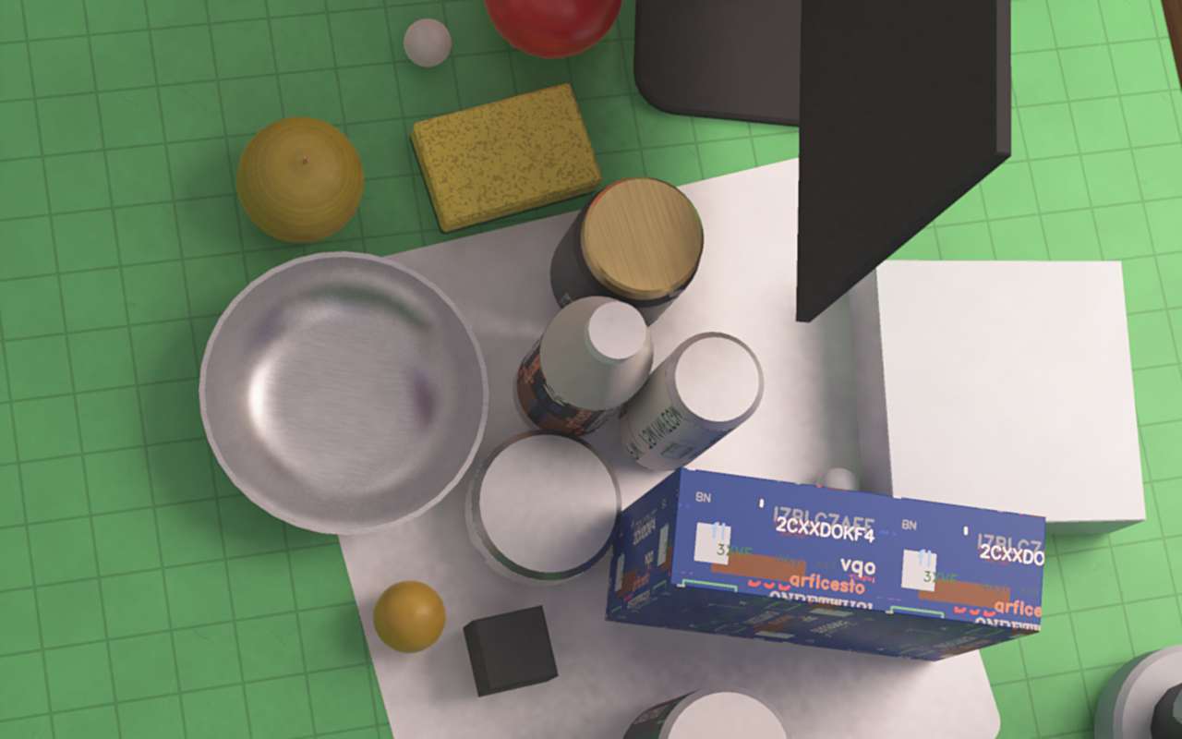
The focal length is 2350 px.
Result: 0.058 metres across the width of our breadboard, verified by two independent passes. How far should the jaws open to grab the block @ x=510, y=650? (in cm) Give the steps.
Depth: about 128.0 cm
Edge pixels: (470, 660), (550, 642)
Size in the image = sqrt((550 - 470)^2 + (660 - 642)^2) = 82 px
Physical size = depth * size in the image / focal length = 128.0 * 82 / 2350 = 4.5 cm
